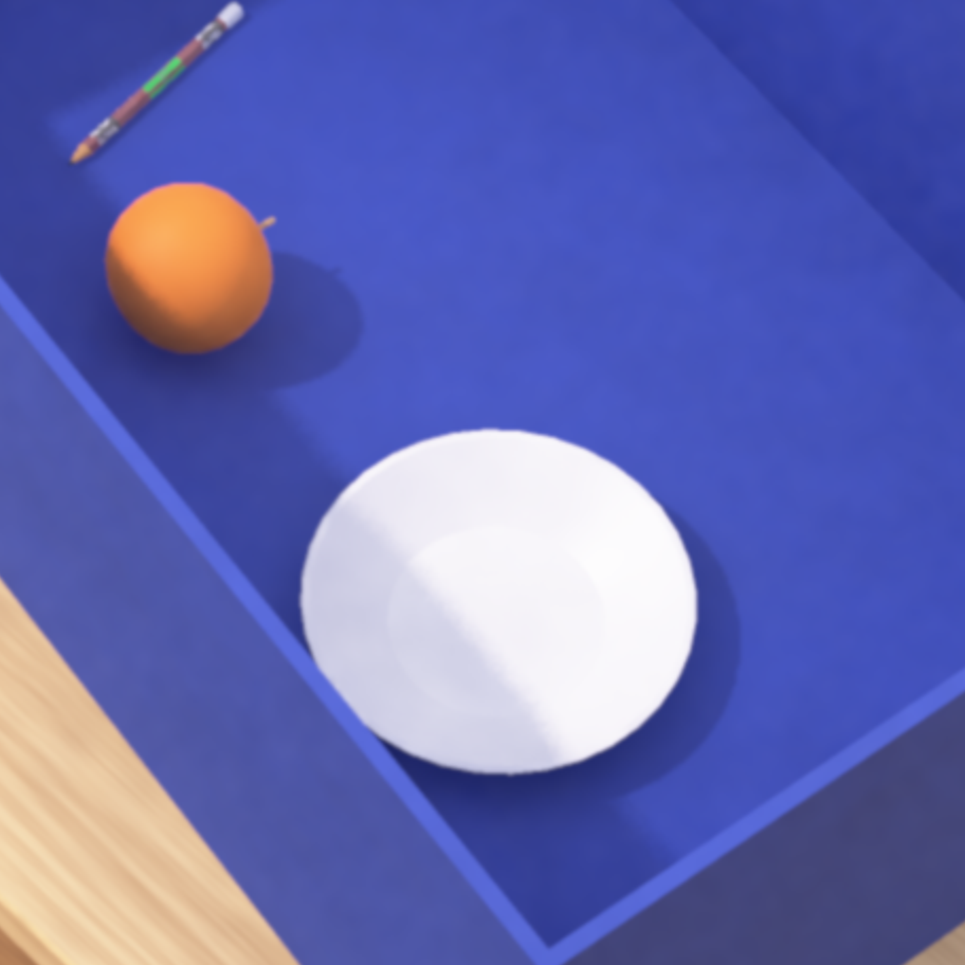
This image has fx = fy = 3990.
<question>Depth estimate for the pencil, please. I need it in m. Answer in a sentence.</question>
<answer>The camera is separated from the pencil by 1.69 metres.</answer>
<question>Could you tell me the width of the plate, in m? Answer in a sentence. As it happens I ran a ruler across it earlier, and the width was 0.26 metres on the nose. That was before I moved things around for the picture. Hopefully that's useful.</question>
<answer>The width of the plate is 0.26 metres.</answer>
